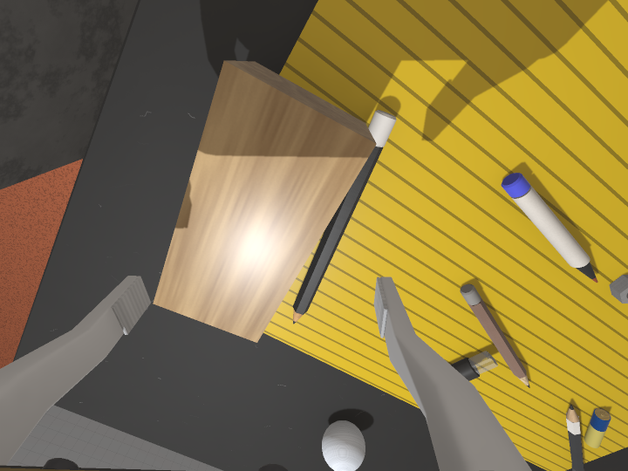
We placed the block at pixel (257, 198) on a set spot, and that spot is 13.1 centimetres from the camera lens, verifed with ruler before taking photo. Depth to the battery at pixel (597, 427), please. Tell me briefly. The battery at pixel (597, 427) is at a depth of 26.6 centimetres.
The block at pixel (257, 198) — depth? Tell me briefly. The block at pixel (257, 198) is at a depth of 13.1 centimetres.
